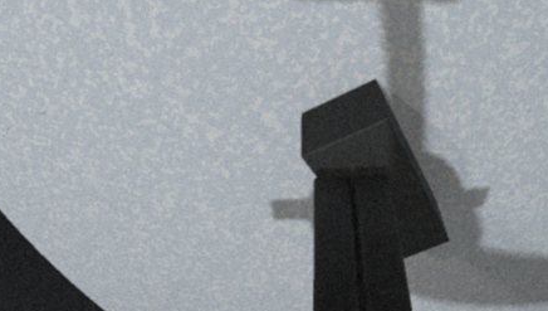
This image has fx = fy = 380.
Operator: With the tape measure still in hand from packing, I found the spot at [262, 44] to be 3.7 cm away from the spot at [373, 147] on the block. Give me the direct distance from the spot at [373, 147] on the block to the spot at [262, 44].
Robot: I get 3.7 cm.
